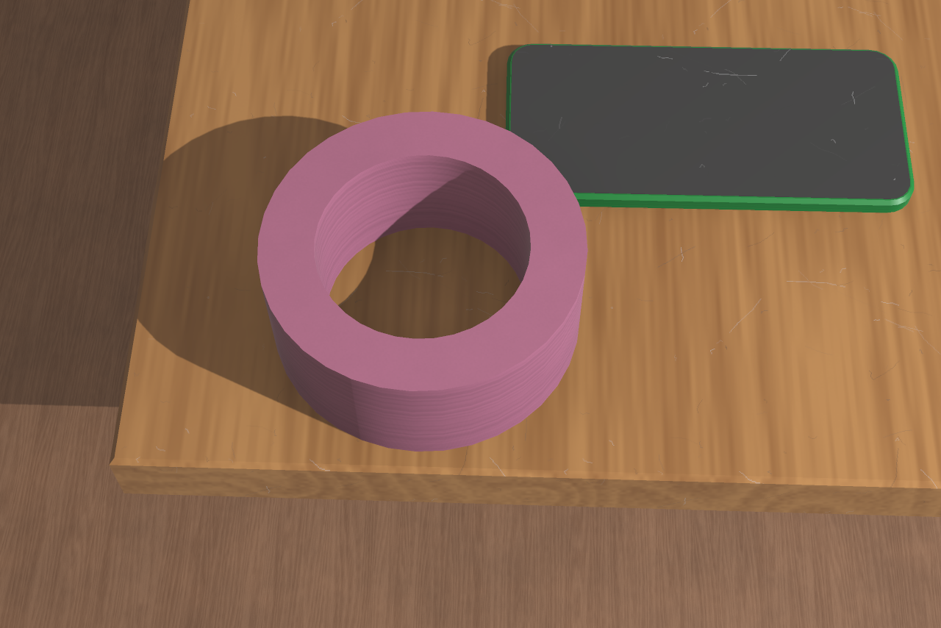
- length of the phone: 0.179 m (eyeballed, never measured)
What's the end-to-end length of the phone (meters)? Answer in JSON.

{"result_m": 0.16}

